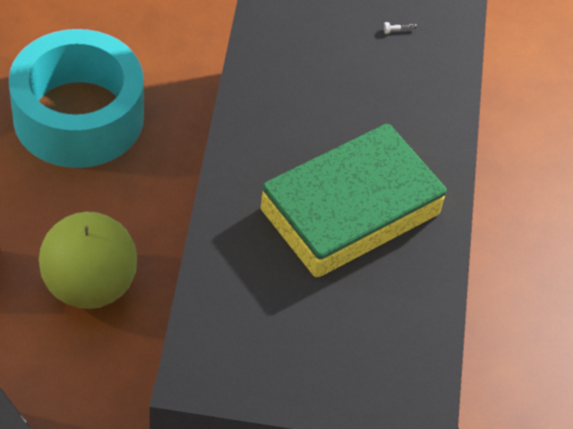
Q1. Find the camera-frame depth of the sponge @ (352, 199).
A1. Approx. 33 inches

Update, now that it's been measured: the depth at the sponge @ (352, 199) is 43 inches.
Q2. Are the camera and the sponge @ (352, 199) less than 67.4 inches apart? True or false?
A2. True

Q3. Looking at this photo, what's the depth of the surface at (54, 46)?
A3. Approx. 60 inches

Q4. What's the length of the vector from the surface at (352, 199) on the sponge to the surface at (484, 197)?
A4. Approx. 18.3 inches

